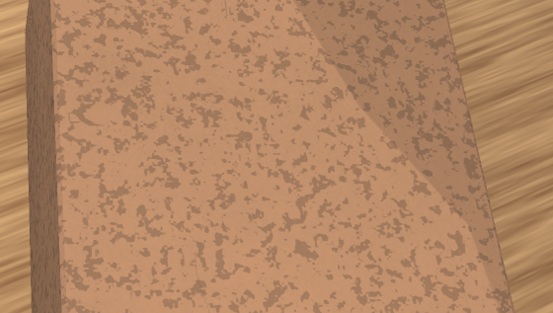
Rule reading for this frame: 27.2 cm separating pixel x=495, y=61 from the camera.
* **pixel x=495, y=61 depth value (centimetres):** 27.2
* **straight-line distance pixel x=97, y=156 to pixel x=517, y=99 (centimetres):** 11.2
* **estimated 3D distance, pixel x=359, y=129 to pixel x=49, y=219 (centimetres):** 4.7
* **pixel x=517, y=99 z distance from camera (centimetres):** 26.8
